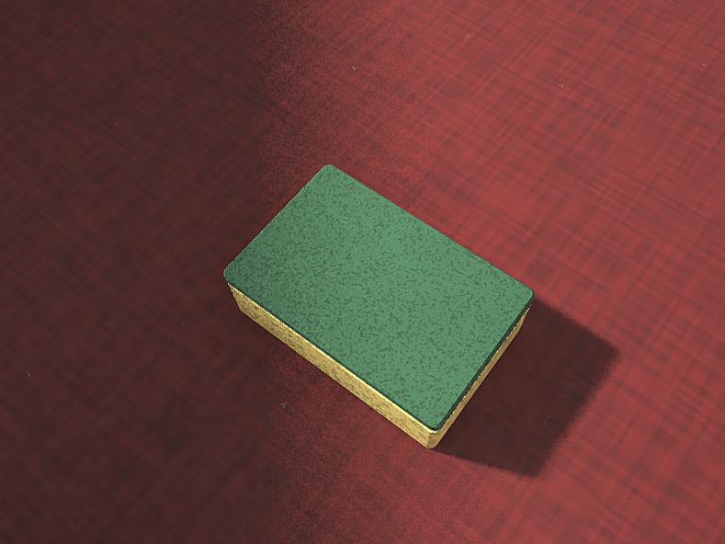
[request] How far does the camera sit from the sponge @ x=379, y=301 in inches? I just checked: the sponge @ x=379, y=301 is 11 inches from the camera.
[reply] 11 inches.
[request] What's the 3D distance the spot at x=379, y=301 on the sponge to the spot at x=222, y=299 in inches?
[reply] 3.5 inches.
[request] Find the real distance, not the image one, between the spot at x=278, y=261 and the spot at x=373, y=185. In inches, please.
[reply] 3.4 inches.
